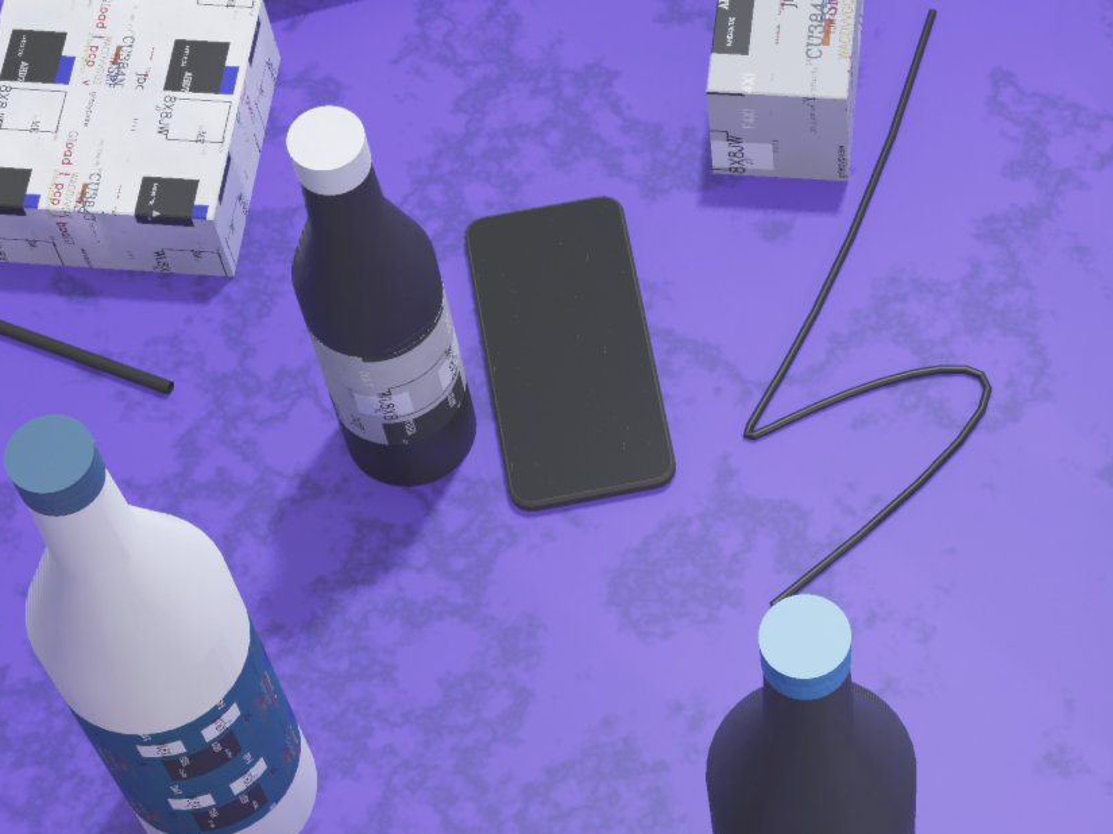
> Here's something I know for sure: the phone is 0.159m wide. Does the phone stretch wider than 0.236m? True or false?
False
